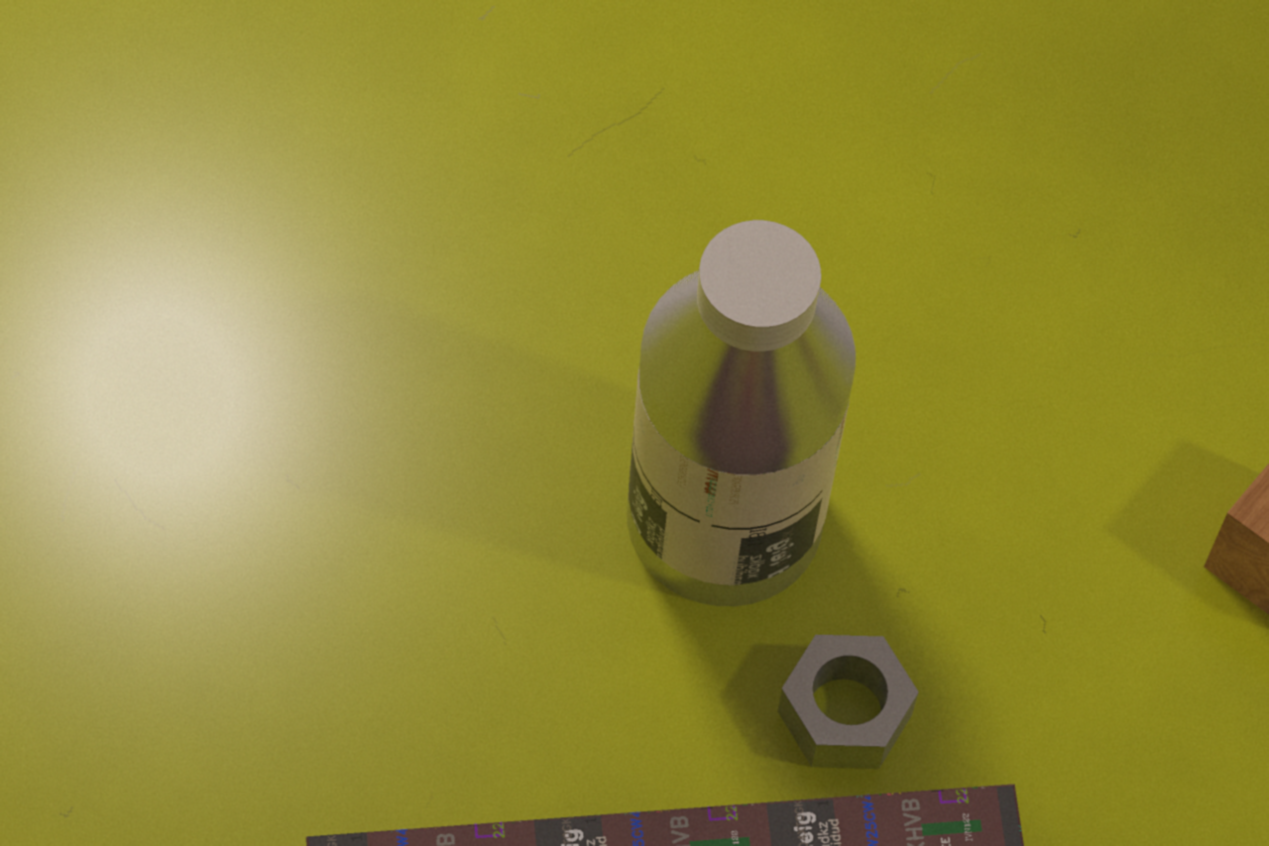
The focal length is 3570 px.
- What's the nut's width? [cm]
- approximately 3.6 cm
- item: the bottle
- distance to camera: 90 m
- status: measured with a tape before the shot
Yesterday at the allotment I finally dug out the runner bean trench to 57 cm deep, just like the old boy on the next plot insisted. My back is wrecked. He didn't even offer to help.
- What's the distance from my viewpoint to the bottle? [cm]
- That 90 m doesn't fit this picture. I'd estimate 90 cm.
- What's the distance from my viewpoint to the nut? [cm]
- approximately 97.6 cm
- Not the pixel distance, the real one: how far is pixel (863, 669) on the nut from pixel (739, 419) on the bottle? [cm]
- approximately 10.8 cm
